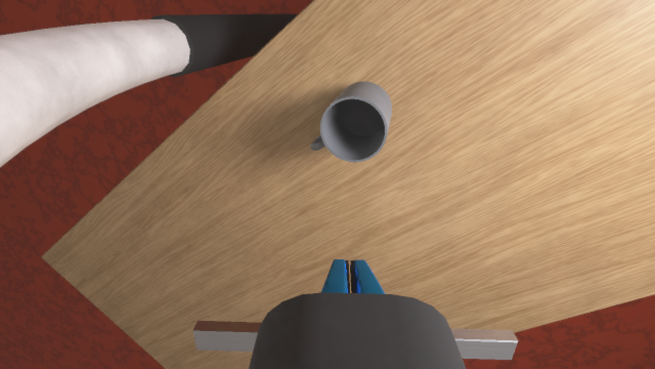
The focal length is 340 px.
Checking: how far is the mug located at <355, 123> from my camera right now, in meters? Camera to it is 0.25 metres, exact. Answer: 0.25
